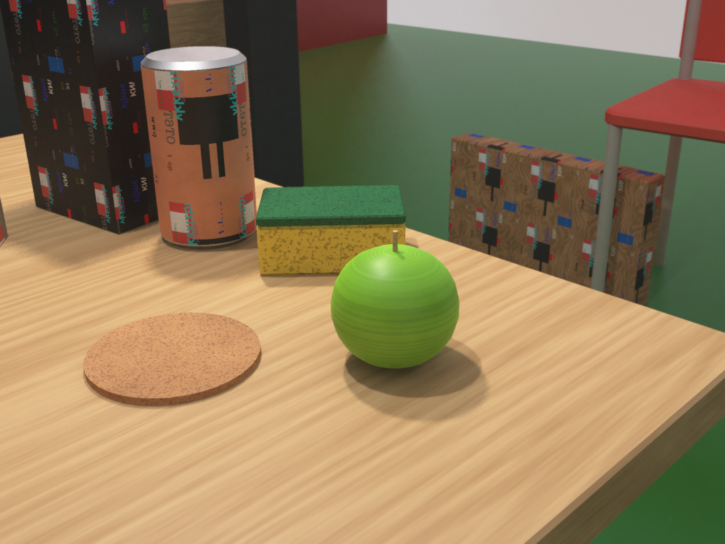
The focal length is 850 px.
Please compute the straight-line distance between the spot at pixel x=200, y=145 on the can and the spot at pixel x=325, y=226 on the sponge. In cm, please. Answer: About 9.6 cm.
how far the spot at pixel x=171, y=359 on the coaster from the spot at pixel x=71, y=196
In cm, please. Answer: About 23.9 cm.
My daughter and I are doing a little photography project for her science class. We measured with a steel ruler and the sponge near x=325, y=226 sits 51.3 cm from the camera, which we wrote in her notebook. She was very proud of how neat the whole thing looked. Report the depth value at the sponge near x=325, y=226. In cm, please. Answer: 51.3 cm.
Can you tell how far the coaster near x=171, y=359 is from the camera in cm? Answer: About 42.3 cm.
